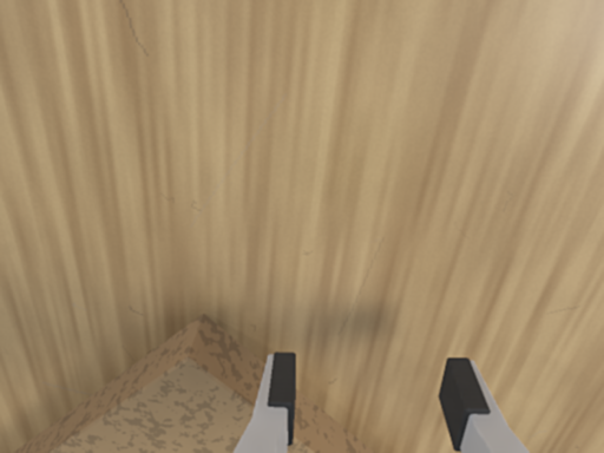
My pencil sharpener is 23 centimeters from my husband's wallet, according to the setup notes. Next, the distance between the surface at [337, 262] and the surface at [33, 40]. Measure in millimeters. ~106 millimeters
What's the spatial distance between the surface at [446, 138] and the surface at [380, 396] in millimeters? About 107 millimeters, straight-line.
